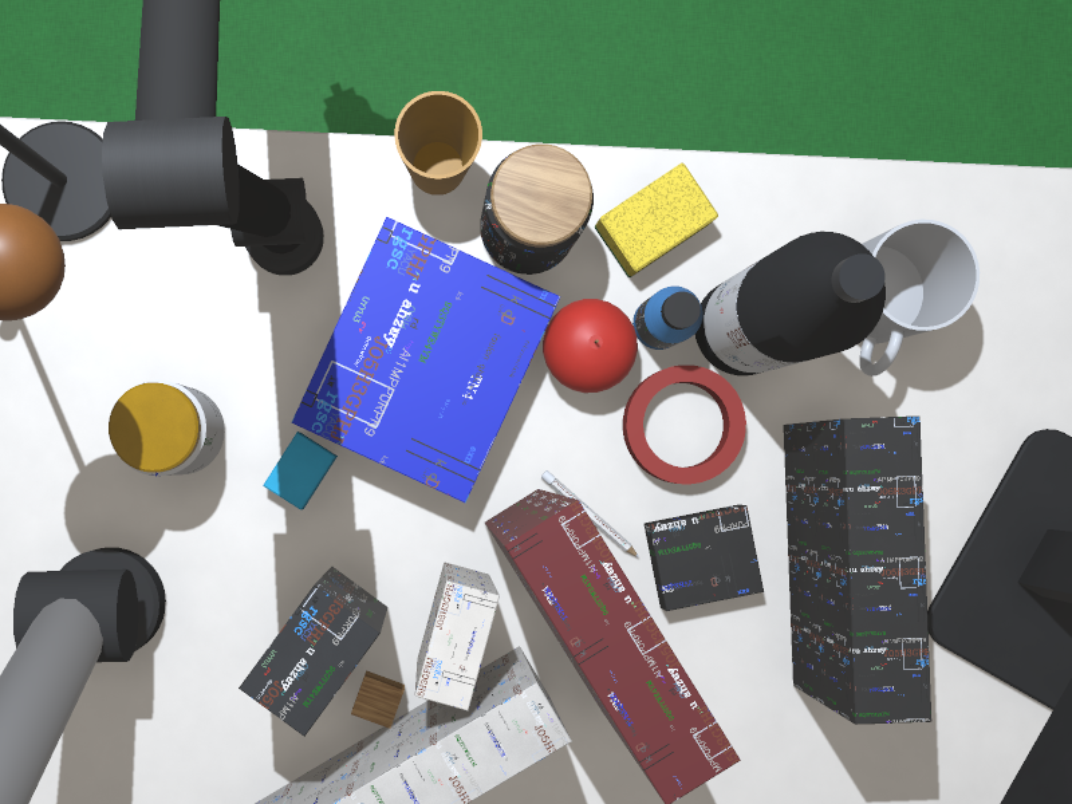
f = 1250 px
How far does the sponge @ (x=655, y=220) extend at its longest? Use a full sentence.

Along its longest axis, the sponge @ (x=655, y=220) measures 9.4 cm.

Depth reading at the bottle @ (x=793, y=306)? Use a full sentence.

The bottle @ (x=793, y=306) is at a depth of 87.1 cm.

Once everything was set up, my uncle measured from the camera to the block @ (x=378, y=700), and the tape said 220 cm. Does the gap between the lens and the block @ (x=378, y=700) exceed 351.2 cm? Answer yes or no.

no

